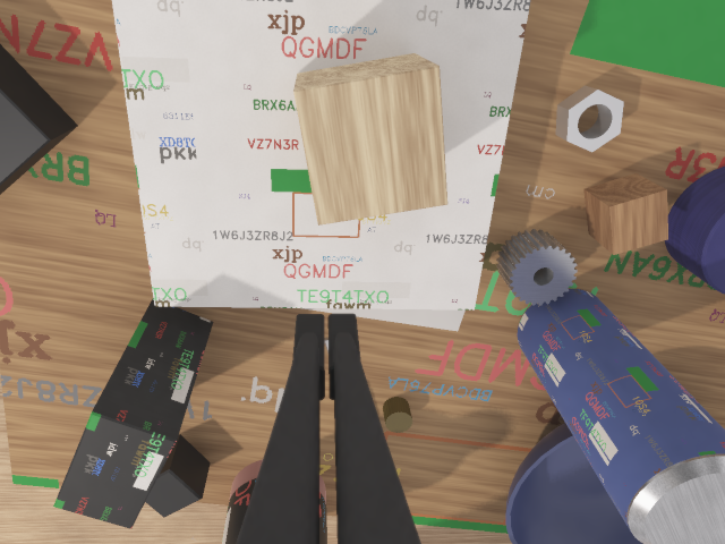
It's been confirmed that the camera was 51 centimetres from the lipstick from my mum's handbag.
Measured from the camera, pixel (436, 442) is 36 centimetres away.
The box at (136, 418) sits 22 centimetres from the camera.
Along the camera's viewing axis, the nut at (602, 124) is 27 centimetres out.
